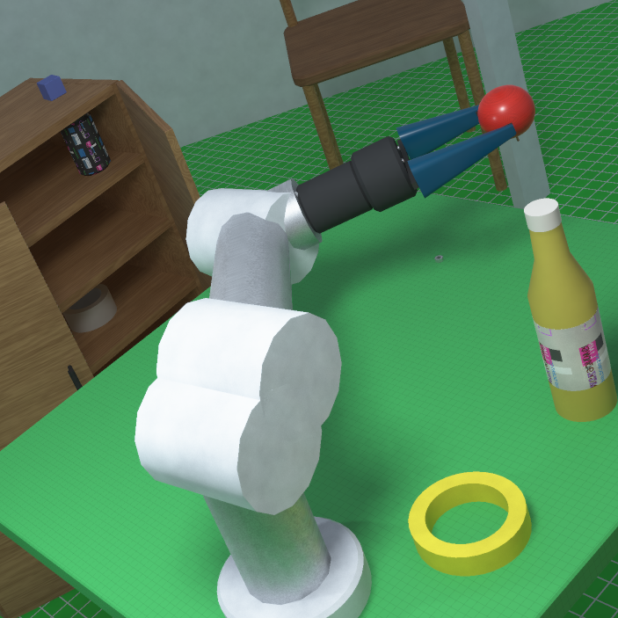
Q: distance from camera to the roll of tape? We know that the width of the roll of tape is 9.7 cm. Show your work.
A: True span = 9.7 cm (from the question)
Edge pixels: (413, 540), (526, 507)
Apparent span = sqrt((526 - 413)^2 + (540 - 507)^2) = 118 px
Focal length: about 1100 px
Depth = focal length * true span / apparent span = 1100 * 9.7 / 118 = 90.4 cm
